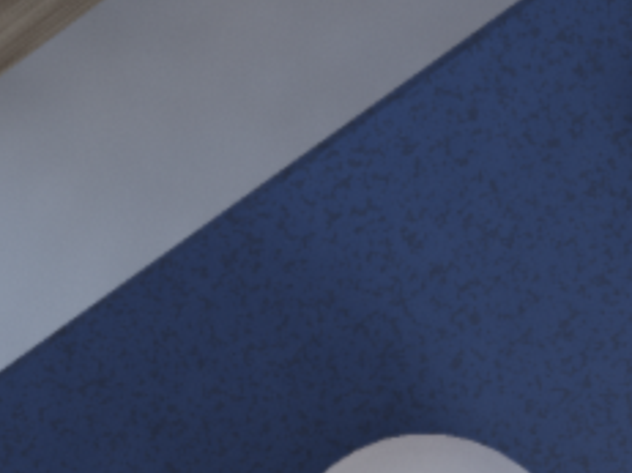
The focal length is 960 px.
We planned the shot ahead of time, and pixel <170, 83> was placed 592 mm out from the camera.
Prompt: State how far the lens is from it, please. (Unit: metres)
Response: 0.592 metres

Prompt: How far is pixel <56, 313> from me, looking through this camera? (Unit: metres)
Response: about 0.604 metres

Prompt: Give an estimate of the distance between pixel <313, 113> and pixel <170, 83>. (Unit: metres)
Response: about 0.088 metres

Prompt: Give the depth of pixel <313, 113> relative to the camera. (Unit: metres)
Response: about 0.59 metres

